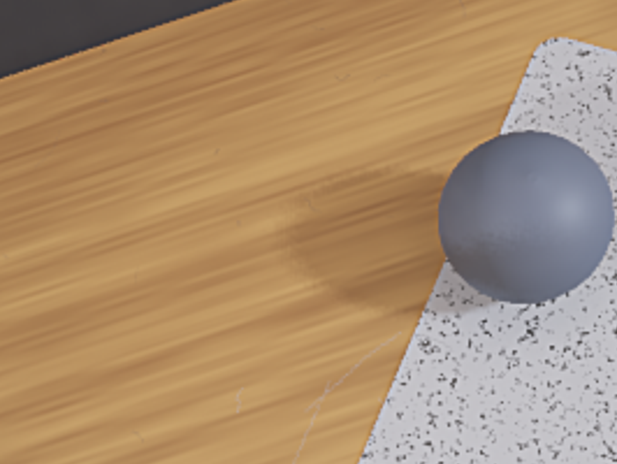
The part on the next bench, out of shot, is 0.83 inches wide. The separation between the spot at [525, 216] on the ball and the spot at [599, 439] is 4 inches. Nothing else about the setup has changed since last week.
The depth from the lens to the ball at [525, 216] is 11 inches.
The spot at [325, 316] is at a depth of 14 inches.
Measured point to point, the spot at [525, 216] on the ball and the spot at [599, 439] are 4 inches apart.
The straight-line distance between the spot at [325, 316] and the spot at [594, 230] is 5 inches.
